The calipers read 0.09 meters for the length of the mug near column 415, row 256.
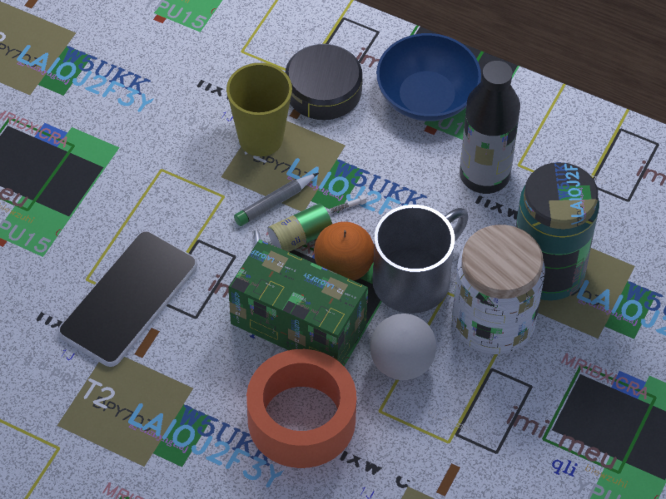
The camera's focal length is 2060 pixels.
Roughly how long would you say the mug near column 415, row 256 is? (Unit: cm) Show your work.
True size = 9.0 cm, as given
There's nothing to calculate: the length is 9.0 cm.
